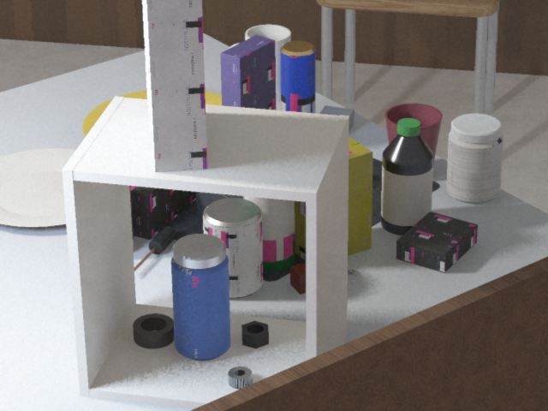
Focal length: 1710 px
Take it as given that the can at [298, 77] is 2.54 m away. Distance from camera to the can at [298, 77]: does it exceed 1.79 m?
yes
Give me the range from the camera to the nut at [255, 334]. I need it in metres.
2.04 m
